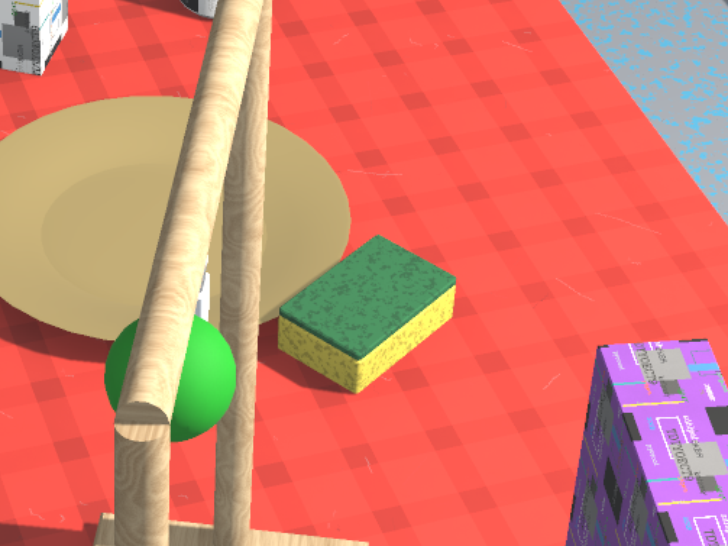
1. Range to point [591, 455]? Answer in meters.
Close to 1.23 m.
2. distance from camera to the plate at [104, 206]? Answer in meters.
Looks like 1.69 m.
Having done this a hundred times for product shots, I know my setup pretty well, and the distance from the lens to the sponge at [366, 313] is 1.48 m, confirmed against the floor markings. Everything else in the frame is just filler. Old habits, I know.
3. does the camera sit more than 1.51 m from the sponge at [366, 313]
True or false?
false
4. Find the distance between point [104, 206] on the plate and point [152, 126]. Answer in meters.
I get 0.08 m.
